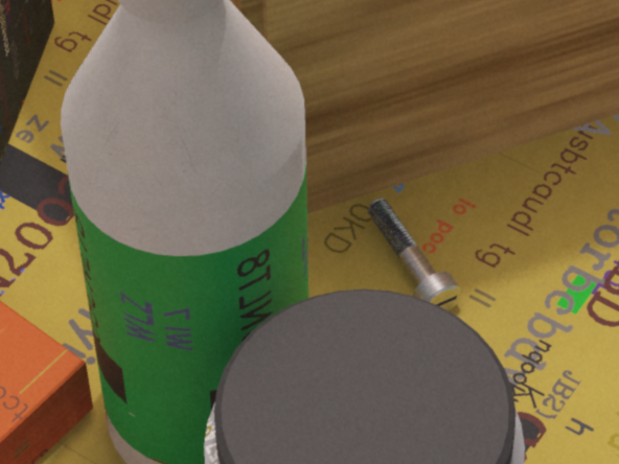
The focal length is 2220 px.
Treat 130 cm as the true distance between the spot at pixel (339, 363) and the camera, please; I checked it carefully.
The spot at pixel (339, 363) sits 130 cm from the camera.
